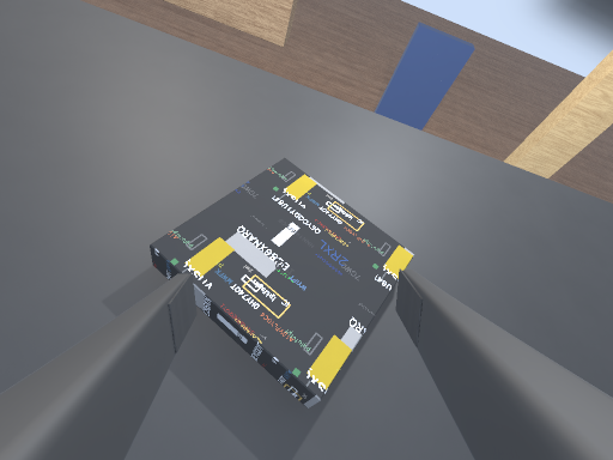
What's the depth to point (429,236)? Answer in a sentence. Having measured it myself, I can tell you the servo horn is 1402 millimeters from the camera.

The distance from the camera to point (429,236) is 334 millimeters.

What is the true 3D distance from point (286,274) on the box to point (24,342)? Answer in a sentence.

The vector from point (286,274) on the box to point (24,342) has a length of 157 millimeters.

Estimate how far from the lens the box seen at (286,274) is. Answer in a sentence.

The distance between the lens and the box seen at (286,274) is 230 millimeters.

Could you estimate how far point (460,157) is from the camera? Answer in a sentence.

The camera is separated from point (460,157) by 444 millimeters.

